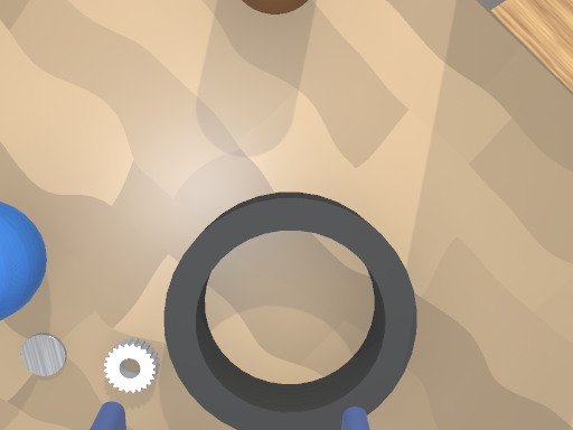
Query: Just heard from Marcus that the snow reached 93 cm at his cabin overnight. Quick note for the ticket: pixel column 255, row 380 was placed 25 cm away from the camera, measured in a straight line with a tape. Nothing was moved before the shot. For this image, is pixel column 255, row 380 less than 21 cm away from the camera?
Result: No
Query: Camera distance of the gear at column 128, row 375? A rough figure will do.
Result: 25 cm
